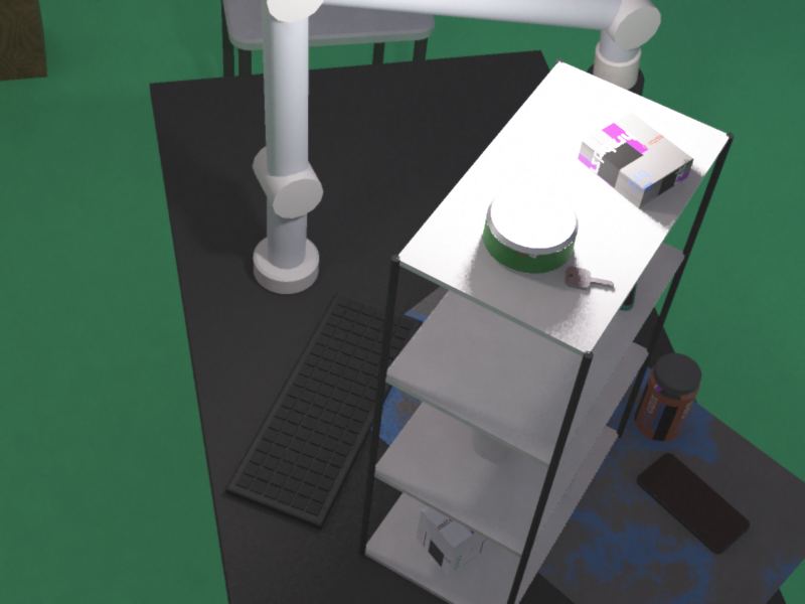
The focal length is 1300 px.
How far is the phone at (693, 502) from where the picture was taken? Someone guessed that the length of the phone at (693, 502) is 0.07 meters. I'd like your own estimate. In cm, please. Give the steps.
True span ~ 14.2 cm
Opposite edges: (651, 465), (735, 540)
Apparent span = sqrt((735 - 651)**2 + (540 - 465)**2) = 113 px
Distance from the camera = focal length * true span / apparent span = 1300 * 14.2 / 113 = 163.4 cm
